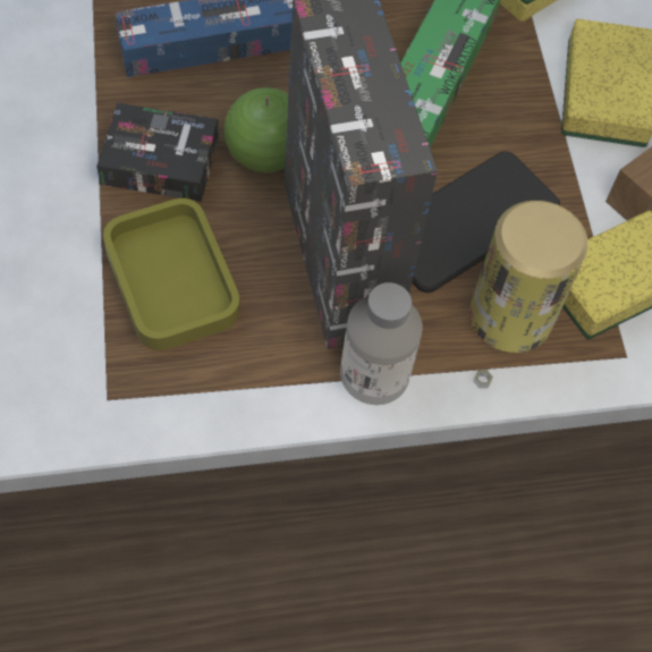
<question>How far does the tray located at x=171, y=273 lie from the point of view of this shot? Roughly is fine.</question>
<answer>Around 97 cm.</answer>
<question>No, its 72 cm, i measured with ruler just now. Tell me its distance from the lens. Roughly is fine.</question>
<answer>The stated value is 72 cm.</answer>
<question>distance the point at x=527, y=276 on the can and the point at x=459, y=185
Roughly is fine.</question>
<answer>I get 14 cm.</answer>
